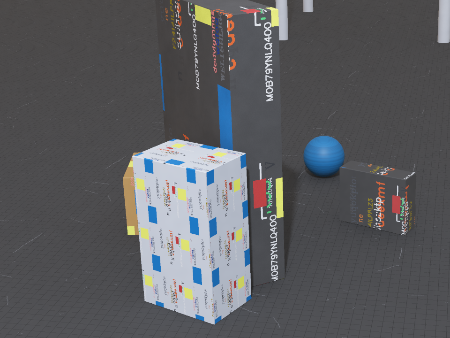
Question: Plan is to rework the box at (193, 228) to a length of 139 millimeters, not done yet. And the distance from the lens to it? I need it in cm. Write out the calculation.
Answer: Physical size ≈ 17.2 cm
Edges: (188, 141), (195, 317)
Size in the image = √((195 - 188)² + (317 - 141)²) = 176 px
Focal length ≈ 880 px
Distance = focal length × physical size / size in the image = 880 × 17.2 / 176 = 86.0 cm
